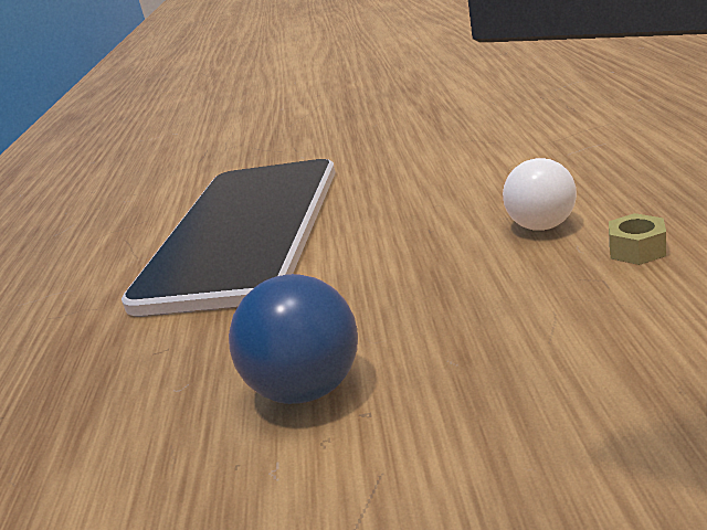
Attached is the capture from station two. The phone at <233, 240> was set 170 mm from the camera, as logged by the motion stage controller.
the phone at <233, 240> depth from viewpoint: 170 mm
